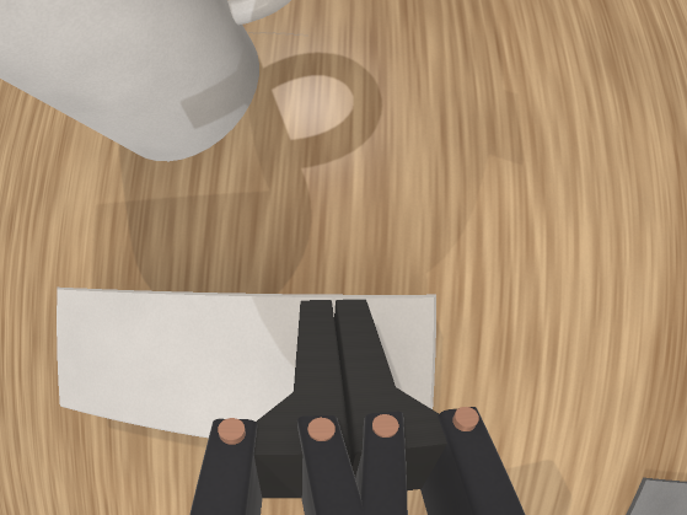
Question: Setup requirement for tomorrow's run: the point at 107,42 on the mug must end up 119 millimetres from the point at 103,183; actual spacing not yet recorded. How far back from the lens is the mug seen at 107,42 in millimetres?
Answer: The camera is 76 millimetres from the mug seen at 107,42.

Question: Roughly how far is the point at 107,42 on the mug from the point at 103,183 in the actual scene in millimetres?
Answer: Roughly 92 millimetres in a straight line.

